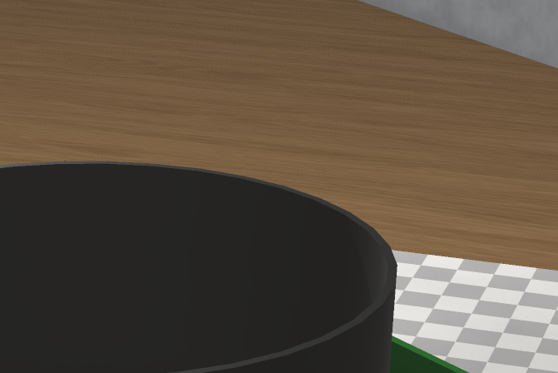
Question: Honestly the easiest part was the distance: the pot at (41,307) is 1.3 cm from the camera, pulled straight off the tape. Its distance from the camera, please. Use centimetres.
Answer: 1.3 cm can't be right. It looks like about 82.4 cm.

